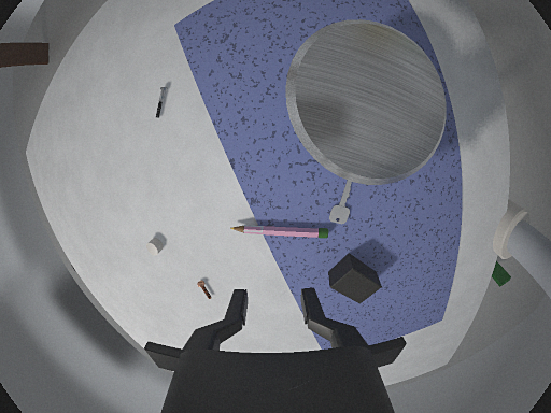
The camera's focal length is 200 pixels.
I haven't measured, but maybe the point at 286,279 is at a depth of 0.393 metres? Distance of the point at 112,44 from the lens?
0.149 metres
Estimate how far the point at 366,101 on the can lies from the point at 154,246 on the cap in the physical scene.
0.286 metres
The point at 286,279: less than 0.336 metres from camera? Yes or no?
Yes
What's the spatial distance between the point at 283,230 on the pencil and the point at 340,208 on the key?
0.062 metres
